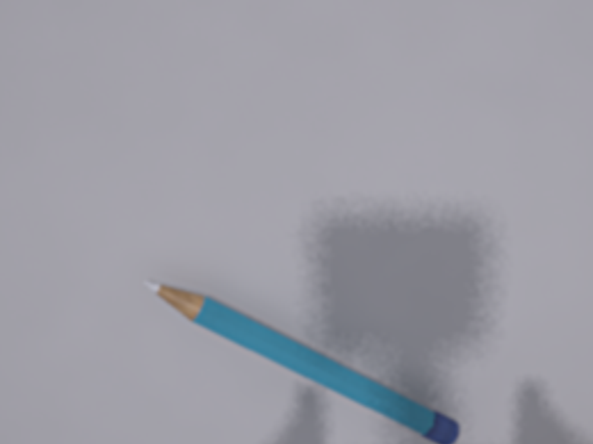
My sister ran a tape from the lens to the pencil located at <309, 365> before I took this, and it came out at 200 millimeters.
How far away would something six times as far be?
That would be 1200 millimeters.
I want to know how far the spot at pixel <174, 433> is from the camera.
Along the camera's viewing axis, the spot at pixel <174, 433> is 217 millimeters out.
